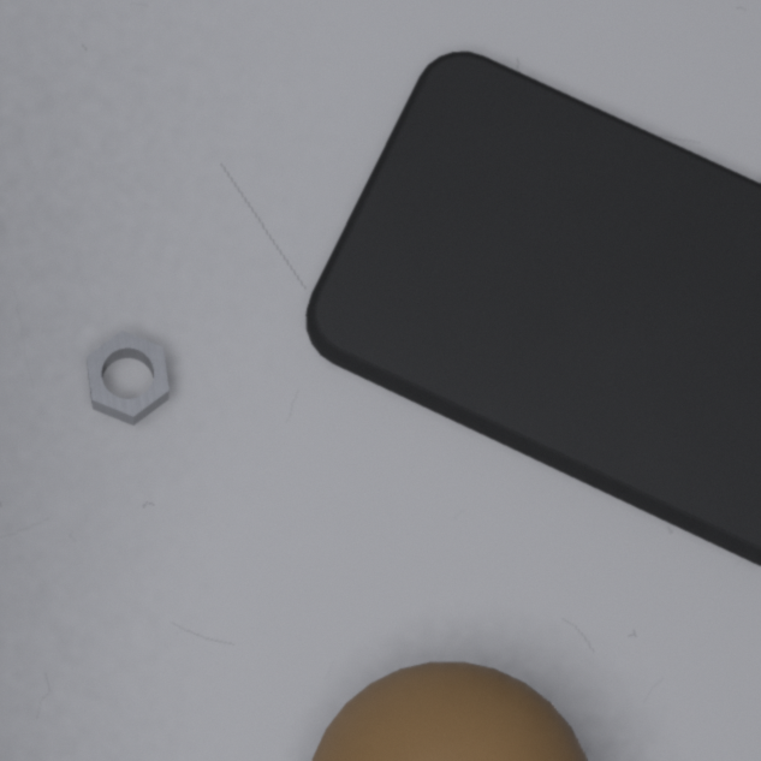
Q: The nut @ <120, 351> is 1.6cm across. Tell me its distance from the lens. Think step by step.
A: True span ≈ 1.6 cm (from the question)
Edges: (89, 382), (166, 373)
Apparent span = √((166 − 89)² + (382 − 373)²) = 78 px
Focal length ≈ 3750 px
Distance = focal length × true span ÷ apparent span = 3750 × 1.6 ÷ 78 = 76.9 cm
